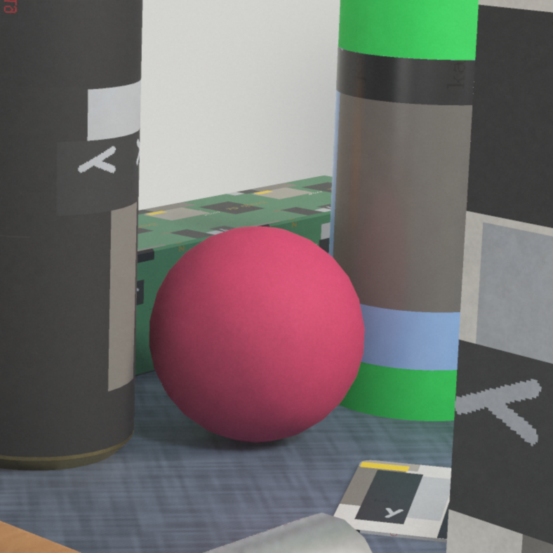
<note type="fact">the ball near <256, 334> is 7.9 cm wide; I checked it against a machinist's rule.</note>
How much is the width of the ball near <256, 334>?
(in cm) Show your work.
Actual span ~ 7.9 cm (your figure)
There's nothing to calculate: the width is 7.9 cm.
